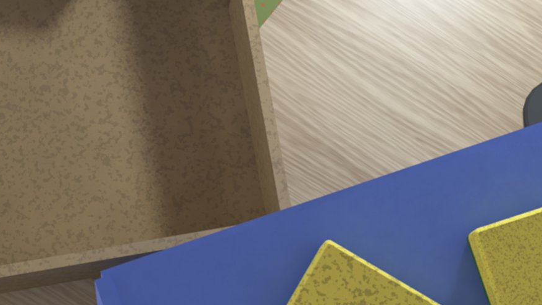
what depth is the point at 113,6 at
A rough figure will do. About 64 inches.
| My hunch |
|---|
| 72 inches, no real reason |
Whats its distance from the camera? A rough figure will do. About 64 inches.
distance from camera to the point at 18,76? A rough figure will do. About 63 inches.
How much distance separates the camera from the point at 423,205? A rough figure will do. About 46 inches.
